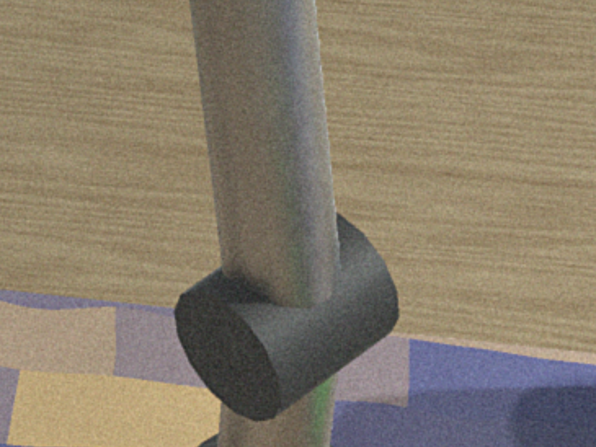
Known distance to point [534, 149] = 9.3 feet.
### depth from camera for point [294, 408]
~5.9 feet

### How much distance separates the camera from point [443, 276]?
~9 feet

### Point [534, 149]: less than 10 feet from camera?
Yes

